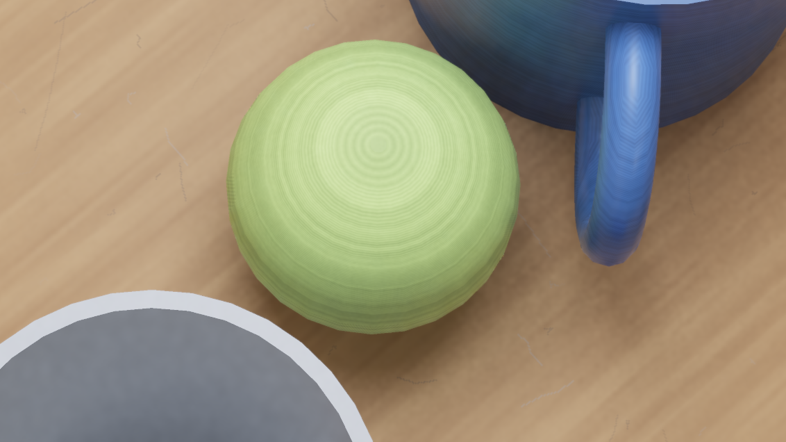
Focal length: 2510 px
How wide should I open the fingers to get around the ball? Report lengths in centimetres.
5.3
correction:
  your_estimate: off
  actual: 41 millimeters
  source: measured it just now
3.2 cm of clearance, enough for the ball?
No
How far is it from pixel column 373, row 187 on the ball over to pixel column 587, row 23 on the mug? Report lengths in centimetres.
3.7
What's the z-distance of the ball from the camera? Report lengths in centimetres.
33.9
